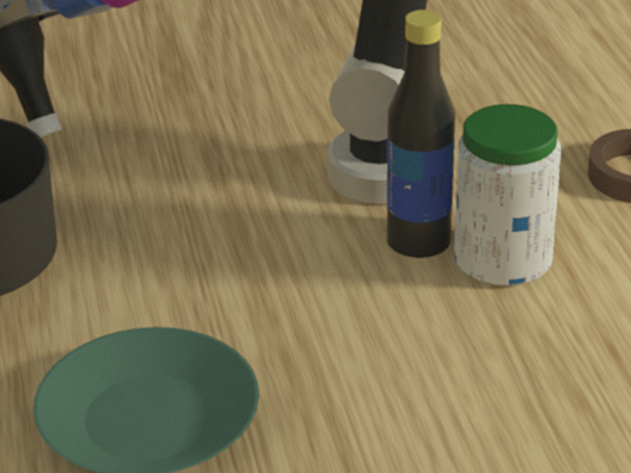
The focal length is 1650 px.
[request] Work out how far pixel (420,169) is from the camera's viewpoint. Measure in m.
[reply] About 1.45 meters.
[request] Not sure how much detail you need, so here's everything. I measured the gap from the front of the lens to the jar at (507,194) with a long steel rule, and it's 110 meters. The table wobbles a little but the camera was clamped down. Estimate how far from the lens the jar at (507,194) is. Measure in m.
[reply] 110 meters can't be right. It looks like about 1.41 meters.
